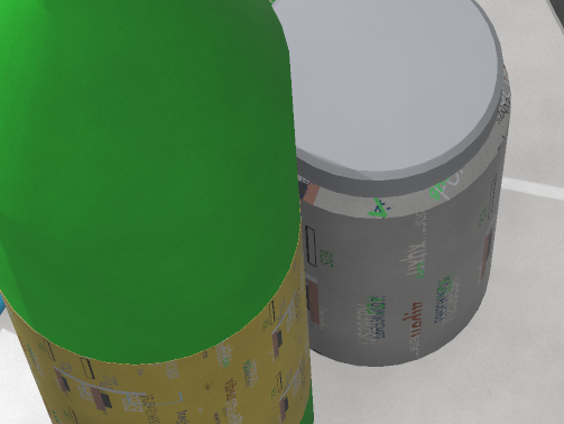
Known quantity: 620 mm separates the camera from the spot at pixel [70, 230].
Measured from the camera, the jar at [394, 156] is 761 mm away.
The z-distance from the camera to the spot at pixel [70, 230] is 620 mm.
